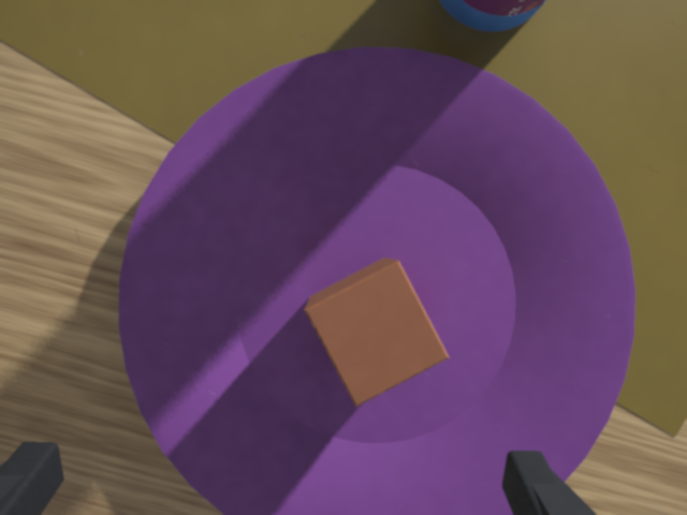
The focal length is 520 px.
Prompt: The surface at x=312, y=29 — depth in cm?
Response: 21.8 cm

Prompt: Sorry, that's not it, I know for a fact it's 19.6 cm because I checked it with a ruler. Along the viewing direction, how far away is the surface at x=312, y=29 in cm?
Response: 19.6 cm

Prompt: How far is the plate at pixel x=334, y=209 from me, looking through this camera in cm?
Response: 19.4 cm

